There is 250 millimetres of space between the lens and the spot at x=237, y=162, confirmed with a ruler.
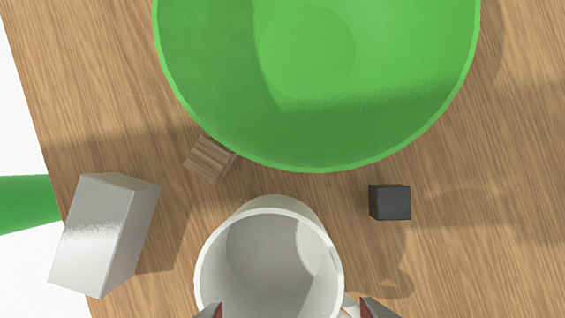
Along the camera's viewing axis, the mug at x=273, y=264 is 244 millimetres out.
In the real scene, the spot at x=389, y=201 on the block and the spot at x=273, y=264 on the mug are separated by 99 millimetres, point to point.
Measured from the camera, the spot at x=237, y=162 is 250 millimetres away.
